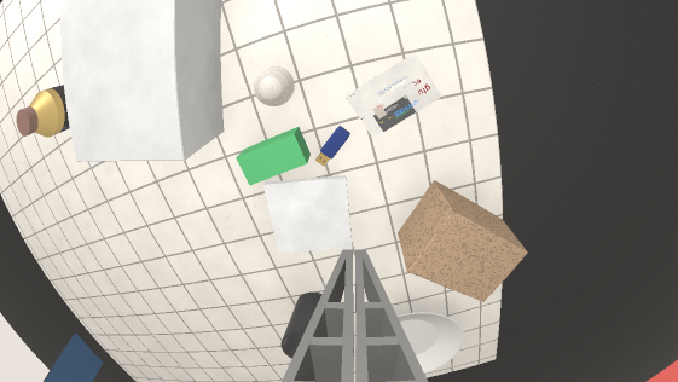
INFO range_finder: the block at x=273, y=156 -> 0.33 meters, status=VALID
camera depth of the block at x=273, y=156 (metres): 0.33
